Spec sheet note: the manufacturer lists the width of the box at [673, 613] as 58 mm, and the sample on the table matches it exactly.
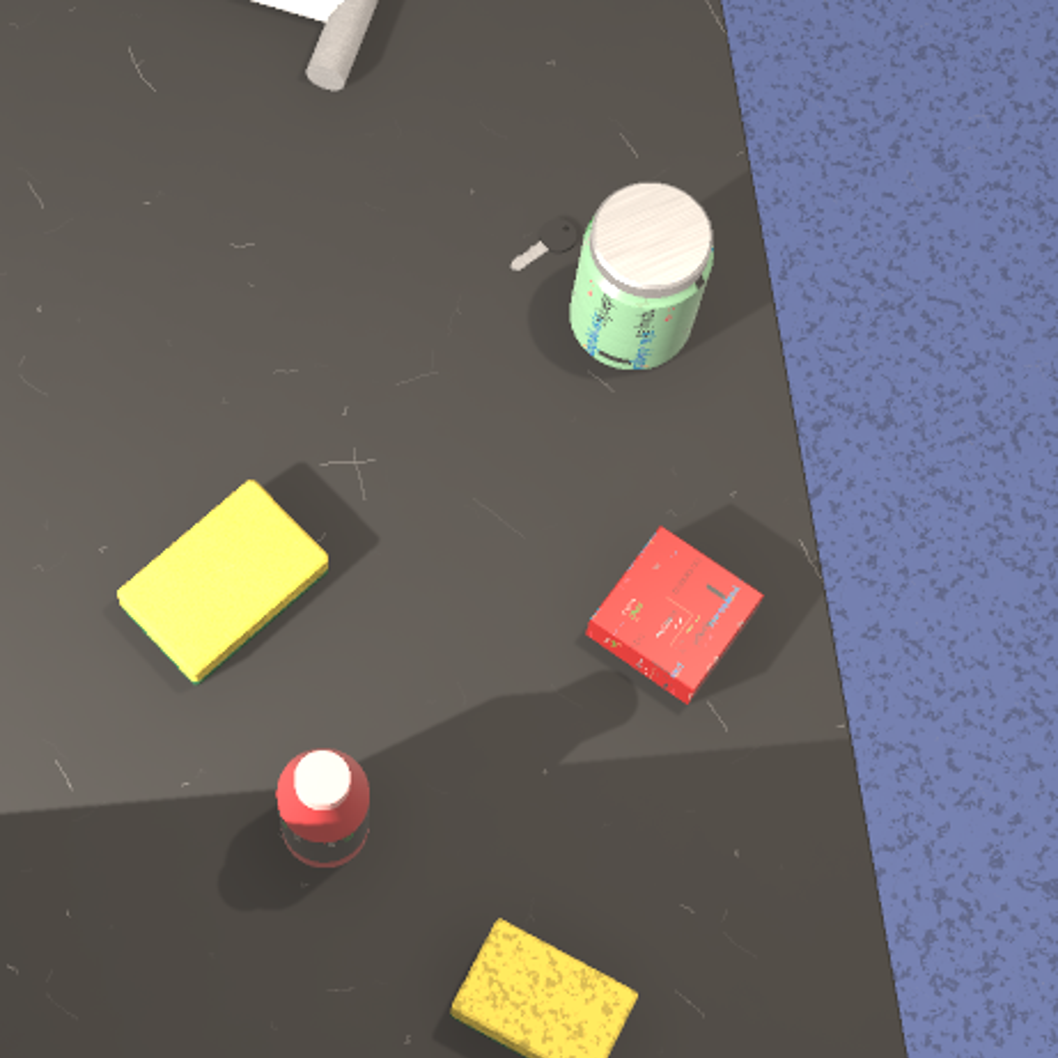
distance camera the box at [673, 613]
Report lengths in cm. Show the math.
True span ≈ 5.8 cm (as stated)
Opposite edges: (622, 577), (727, 651)
Span in the image = √((727 − 622)² + (651 − 577)²) = 128 px
Focal length ≈ 2200 px
Distance from the camera = focal length × true span ÷ span in the image = 2200 × 5.8 ÷ 128 = 99.7 cm
